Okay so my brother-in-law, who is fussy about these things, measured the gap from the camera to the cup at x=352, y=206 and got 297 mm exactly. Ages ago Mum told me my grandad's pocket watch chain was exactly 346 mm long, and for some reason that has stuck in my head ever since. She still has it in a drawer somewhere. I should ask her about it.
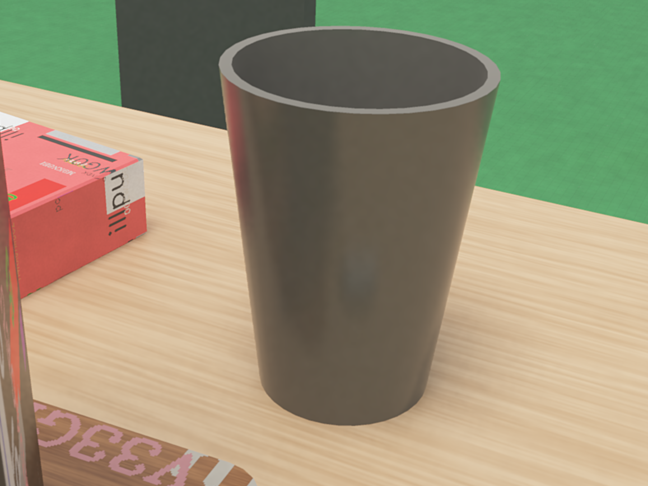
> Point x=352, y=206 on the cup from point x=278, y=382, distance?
about 82 mm
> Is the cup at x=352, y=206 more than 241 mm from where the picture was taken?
yes
